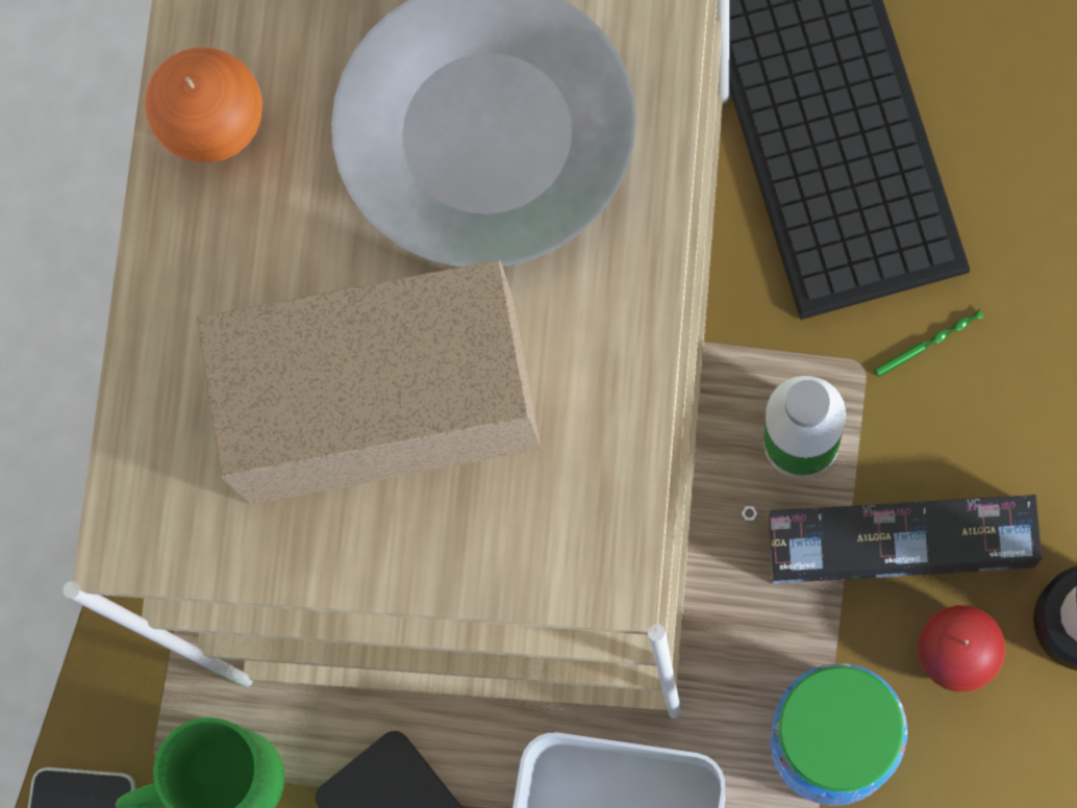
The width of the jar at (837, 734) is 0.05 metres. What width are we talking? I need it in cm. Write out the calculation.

Physical size ≈ 5.0 cm (as stated)
No estimate is needed, so the answer is 5.0 cm.
